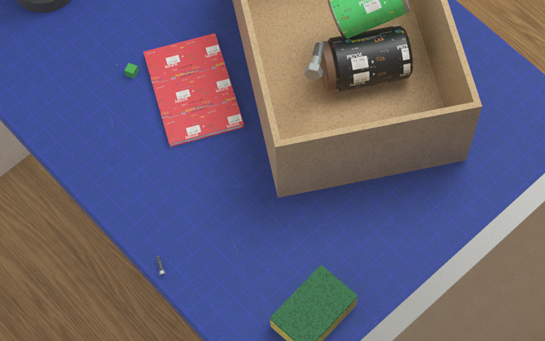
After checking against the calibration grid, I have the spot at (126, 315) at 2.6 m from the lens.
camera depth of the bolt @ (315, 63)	1.71 m
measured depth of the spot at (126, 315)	2.6 m
